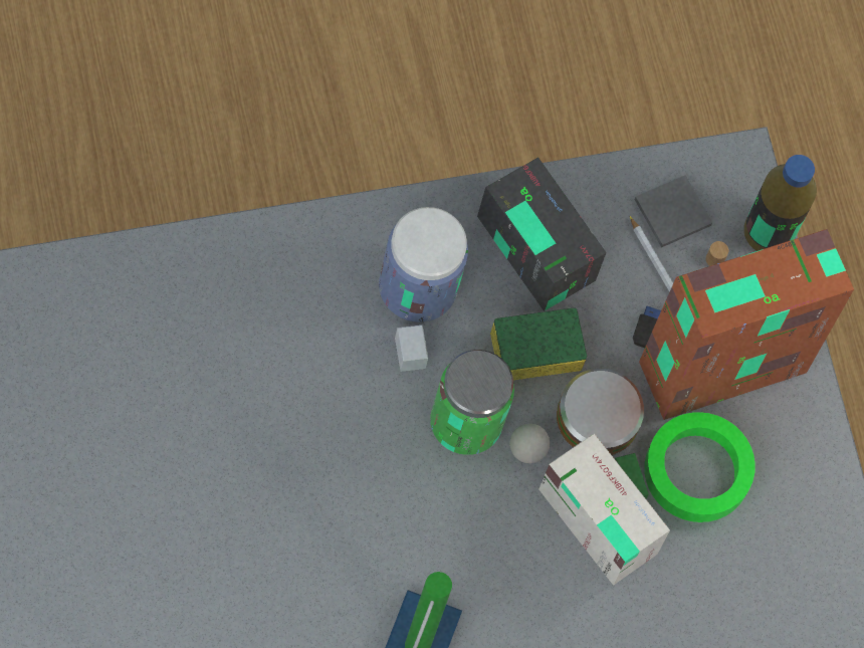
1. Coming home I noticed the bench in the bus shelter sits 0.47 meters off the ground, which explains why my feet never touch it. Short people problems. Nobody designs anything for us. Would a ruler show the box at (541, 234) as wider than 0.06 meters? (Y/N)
Y
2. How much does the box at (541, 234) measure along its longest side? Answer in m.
0.14 meters
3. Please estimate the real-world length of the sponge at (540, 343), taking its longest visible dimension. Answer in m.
0.09 meters
